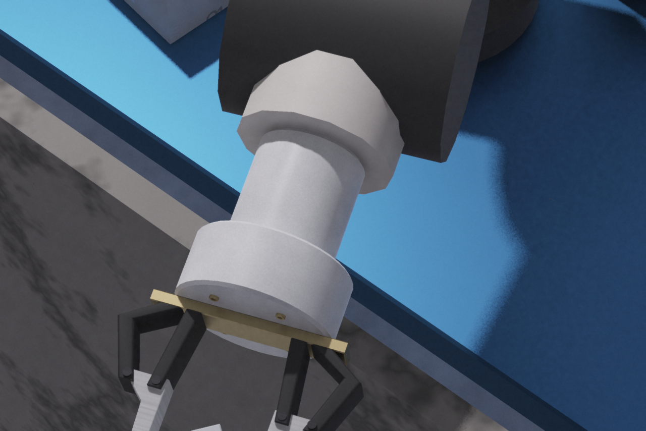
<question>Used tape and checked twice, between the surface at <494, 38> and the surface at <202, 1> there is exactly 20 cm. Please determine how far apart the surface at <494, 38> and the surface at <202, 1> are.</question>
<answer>20 cm</answer>
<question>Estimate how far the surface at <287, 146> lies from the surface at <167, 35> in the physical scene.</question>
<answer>about 38.2 cm</answer>
